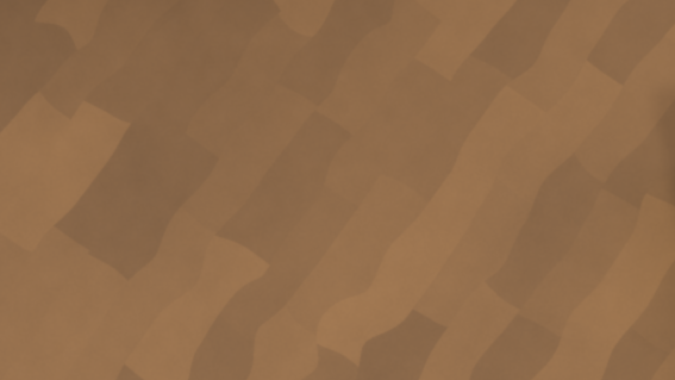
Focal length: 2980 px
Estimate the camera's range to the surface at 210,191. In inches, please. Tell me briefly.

The z-distance from the camera to the surface at 210,191 is 33.1 in.

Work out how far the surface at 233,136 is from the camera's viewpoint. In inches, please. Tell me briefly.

The z-distance from the camera to the surface at 233,136 is 33.2 in.

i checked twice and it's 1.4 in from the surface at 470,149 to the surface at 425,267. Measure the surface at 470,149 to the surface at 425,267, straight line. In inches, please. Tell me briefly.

Straight-line distance, the surface at 470,149 to the surface at 425,267: 1.4 in.

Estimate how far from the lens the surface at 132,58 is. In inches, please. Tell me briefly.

Measured from the camera, the surface at 132,58 is 32.6 in away.

